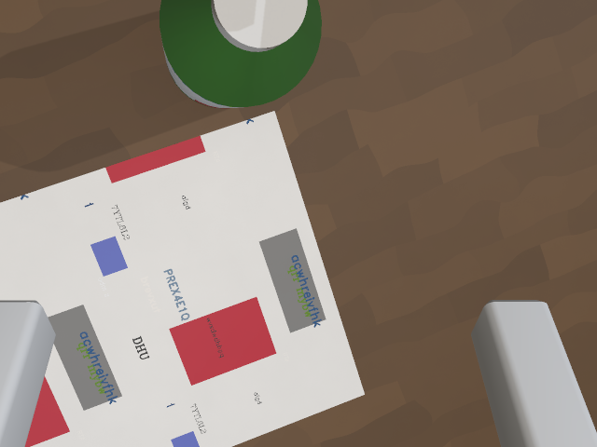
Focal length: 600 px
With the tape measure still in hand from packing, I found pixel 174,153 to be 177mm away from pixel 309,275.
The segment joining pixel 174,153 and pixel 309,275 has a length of 177mm.
